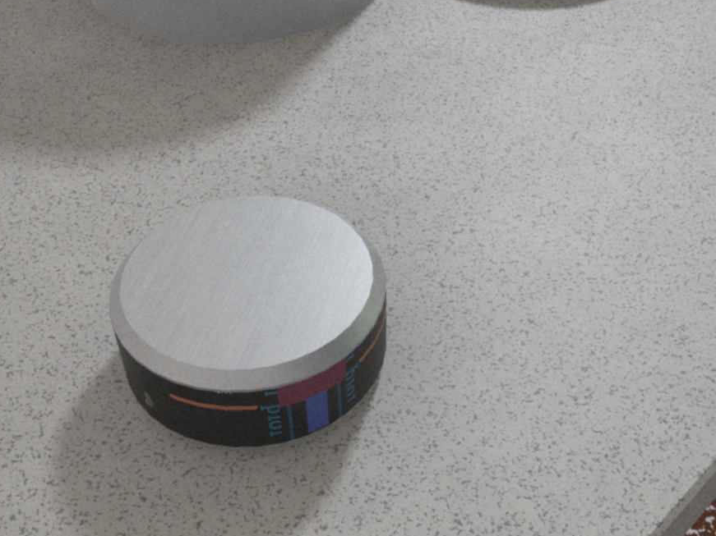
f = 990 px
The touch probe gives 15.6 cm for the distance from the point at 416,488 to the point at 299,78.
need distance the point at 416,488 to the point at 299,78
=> 15.6 cm.
